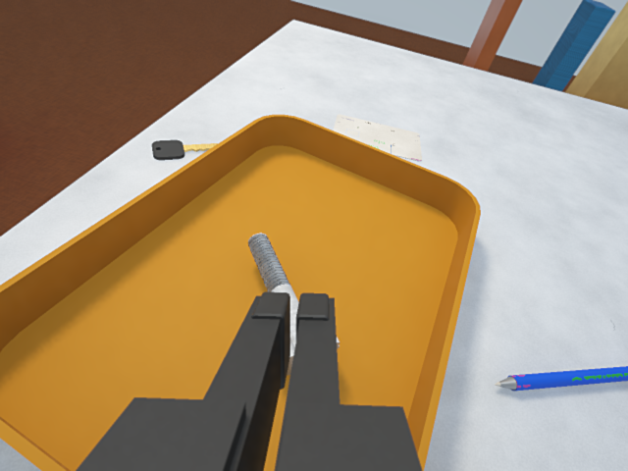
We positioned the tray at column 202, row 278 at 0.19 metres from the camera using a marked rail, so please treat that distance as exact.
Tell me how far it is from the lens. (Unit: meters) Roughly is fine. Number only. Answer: 0.19
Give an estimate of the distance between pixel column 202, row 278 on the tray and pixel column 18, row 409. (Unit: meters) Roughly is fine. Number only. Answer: 0.09
